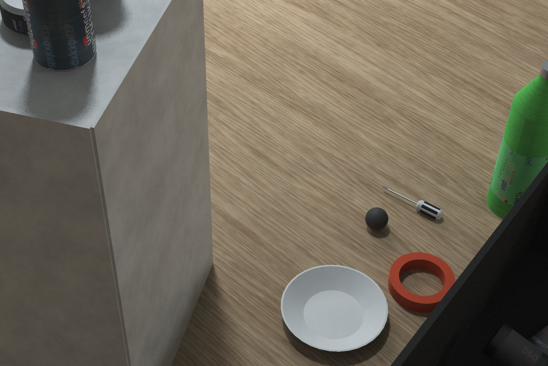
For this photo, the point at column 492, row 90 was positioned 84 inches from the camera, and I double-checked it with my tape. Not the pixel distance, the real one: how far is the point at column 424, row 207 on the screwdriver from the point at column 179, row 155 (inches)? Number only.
25.3
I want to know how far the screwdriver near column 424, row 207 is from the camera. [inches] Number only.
72.5
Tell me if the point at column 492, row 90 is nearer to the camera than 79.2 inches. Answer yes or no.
no
